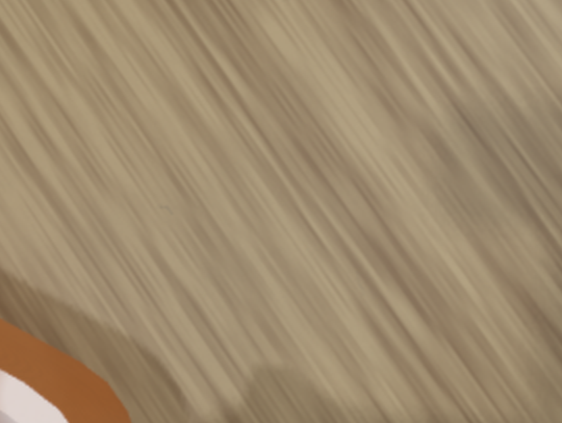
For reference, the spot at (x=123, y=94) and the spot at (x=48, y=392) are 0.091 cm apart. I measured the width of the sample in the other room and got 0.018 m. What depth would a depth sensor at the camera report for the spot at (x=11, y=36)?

Approximately 0.206 m.

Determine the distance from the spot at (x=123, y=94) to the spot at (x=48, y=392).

I think there's been a mix-up: it looks like 0.091 m, not 0.091 cm.

